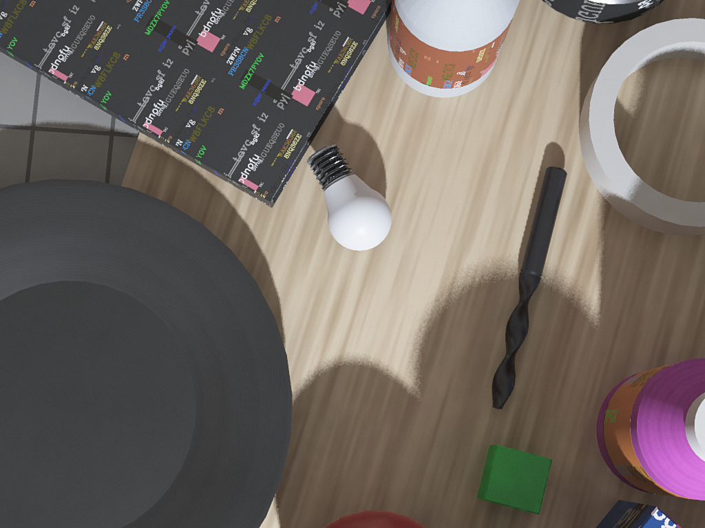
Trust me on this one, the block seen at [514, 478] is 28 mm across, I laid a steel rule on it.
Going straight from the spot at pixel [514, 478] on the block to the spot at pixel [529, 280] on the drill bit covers 95 mm.
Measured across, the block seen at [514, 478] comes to 28 mm.
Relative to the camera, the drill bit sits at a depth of 583 mm.
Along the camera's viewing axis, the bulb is 567 mm out.
